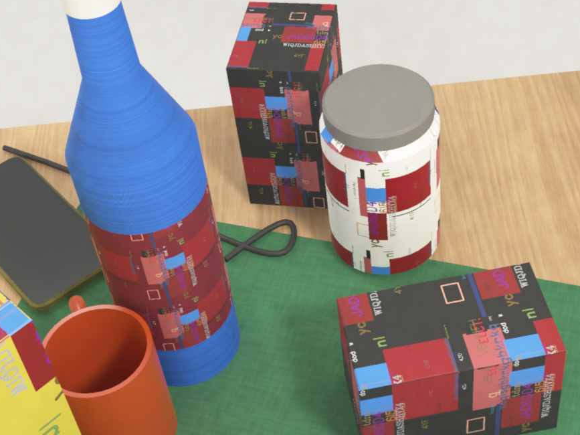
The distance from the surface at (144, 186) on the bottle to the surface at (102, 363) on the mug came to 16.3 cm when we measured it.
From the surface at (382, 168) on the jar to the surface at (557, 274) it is 16.2 cm.
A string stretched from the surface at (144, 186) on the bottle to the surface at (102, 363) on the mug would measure 16.3 cm.
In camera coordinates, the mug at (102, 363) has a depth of 72.5 cm.
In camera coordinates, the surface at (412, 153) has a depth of 71.1 cm.
